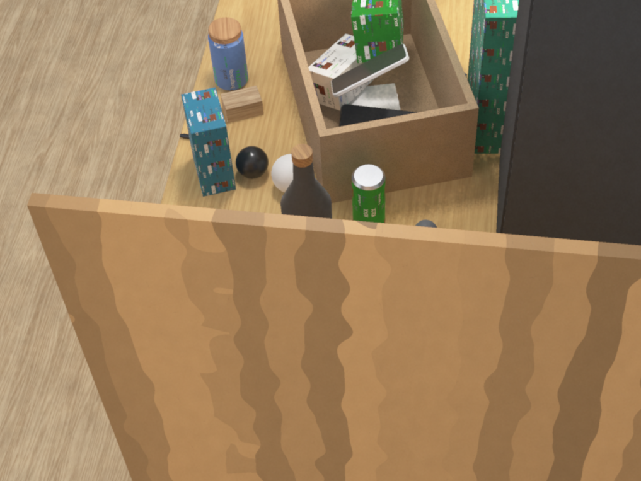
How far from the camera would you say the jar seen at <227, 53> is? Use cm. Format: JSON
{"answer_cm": 207}

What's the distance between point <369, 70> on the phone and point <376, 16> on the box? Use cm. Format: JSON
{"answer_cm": 9}

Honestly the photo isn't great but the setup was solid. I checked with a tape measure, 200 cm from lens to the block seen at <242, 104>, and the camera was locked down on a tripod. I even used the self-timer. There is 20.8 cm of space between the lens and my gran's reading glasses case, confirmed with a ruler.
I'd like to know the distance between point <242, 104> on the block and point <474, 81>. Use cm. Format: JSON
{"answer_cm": 40}

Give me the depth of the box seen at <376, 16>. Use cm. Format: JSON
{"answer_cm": 188}

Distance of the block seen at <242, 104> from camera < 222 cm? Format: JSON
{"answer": true}

